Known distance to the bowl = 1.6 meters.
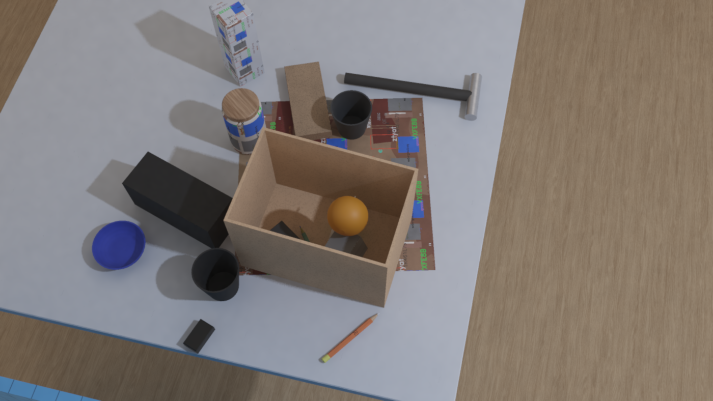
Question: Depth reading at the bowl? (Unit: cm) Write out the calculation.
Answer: Depth = 160.0 cm (given)
No estimate is needed, so the answer is 160.0 cm.
